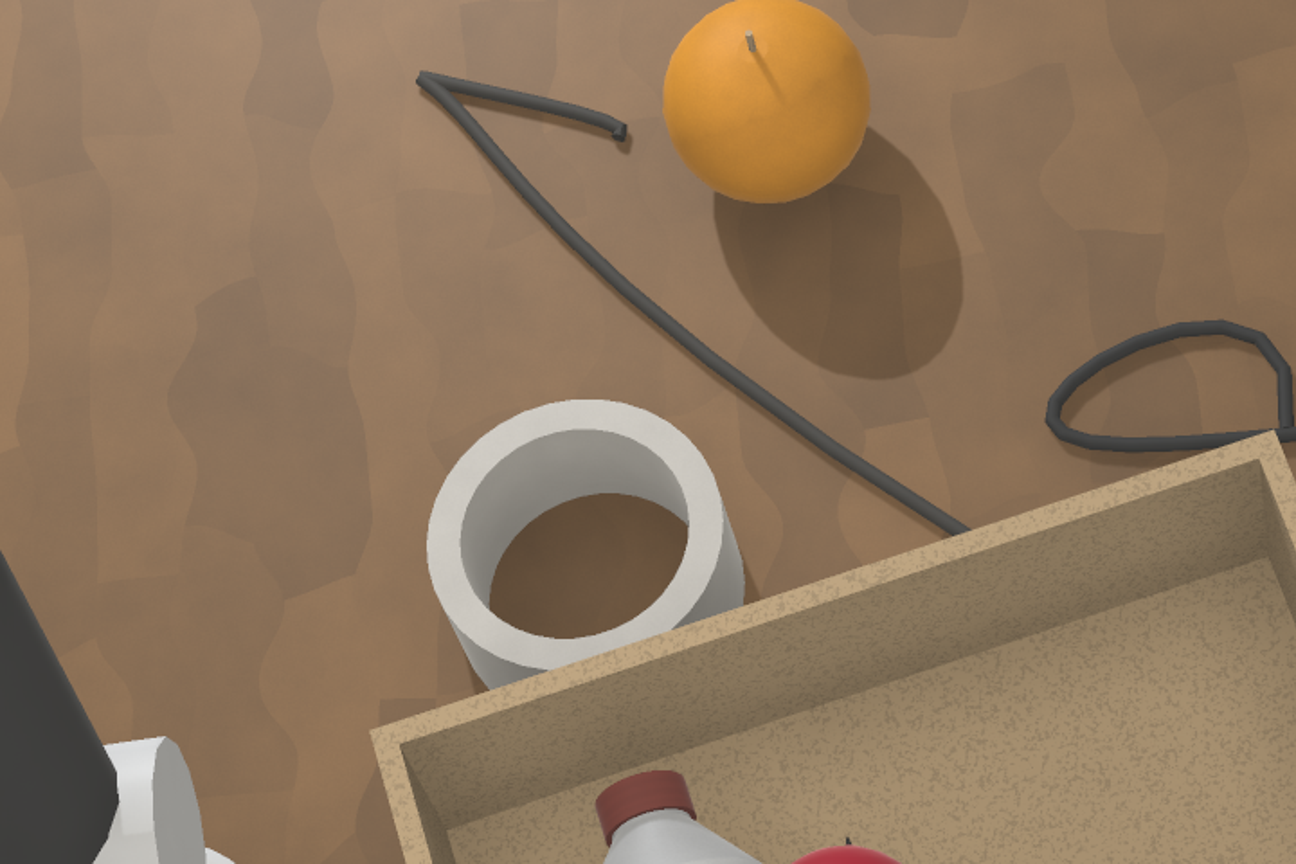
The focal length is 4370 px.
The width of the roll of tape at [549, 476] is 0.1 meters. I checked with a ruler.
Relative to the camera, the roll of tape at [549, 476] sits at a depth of 1.5 meters.
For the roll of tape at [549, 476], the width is 0.1 meters.
